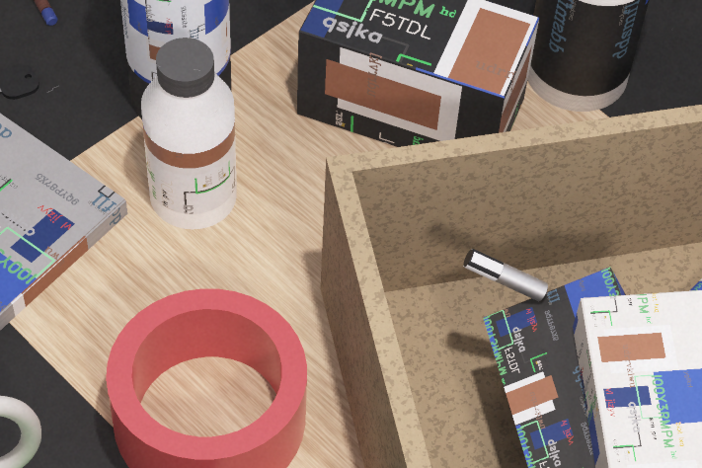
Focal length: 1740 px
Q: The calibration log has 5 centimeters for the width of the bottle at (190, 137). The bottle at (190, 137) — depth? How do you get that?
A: True size ≈ 5.0 cm (your figure)
Opposite edges: (145, 135), (234, 130)
Size in the image = √((234 − 145)² + (135 − 130)²) = 89 px
Distance = focal length × true size / size in the image = 1740 × 5.0 / 89 = 97.8 cm
